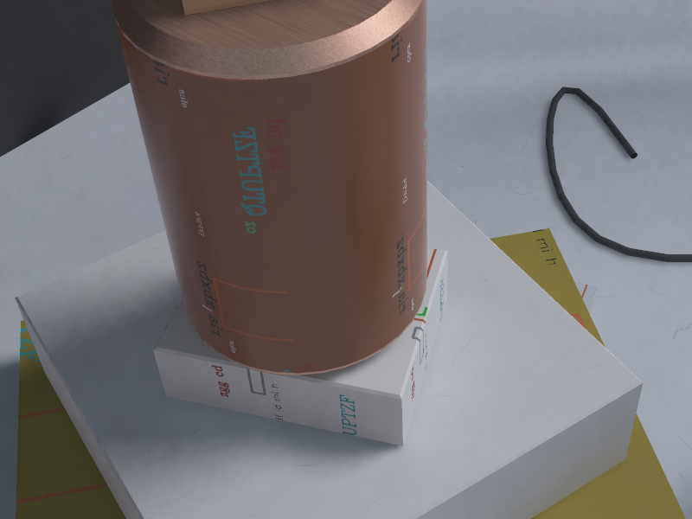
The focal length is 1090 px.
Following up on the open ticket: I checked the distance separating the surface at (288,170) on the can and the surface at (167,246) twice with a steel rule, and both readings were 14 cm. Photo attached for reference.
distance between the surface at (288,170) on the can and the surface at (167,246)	14 cm.
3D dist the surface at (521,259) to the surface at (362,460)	14 cm.
